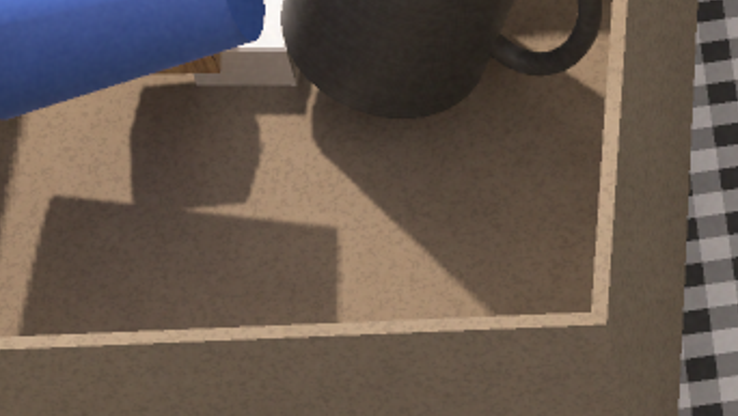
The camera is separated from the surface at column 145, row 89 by 1.55 m.
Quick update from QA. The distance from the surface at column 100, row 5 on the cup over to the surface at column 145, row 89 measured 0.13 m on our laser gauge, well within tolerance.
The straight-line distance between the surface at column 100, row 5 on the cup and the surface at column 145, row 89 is 0.13 m.
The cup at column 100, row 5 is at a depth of 1.42 m.
